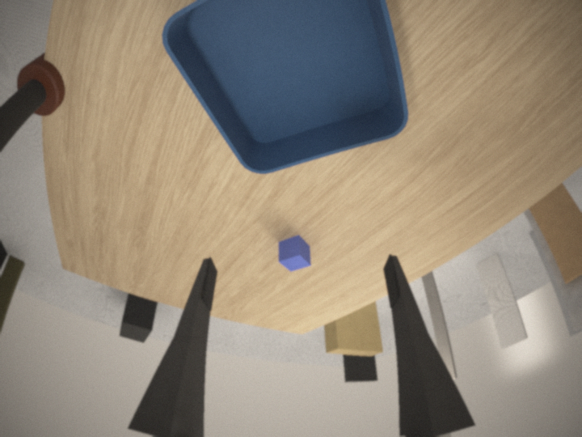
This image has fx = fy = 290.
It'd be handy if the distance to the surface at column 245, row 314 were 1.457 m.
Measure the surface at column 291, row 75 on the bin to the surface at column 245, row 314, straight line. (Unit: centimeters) Roughly 80 cm.
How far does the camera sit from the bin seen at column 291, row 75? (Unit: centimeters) I'd estimate 31.5 cm.
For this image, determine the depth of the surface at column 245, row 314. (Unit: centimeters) Approximately 92.4 cm.
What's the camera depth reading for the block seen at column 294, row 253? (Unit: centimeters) 54.8 cm, roughly.
